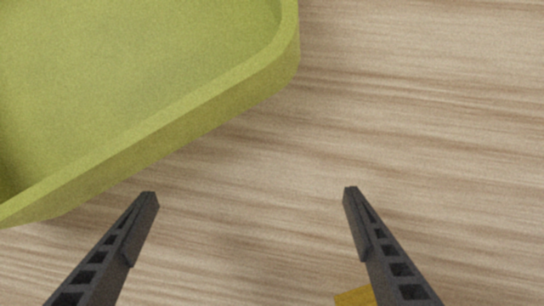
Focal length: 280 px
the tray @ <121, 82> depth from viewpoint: 6.5 inches.
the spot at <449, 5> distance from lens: 5.8 inches.
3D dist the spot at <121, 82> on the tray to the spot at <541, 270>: 9.5 inches.
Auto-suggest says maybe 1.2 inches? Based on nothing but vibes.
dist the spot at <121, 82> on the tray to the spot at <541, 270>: 9.5 inches.
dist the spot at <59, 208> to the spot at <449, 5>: 9.2 inches.
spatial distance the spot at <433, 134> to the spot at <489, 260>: 2.7 inches.
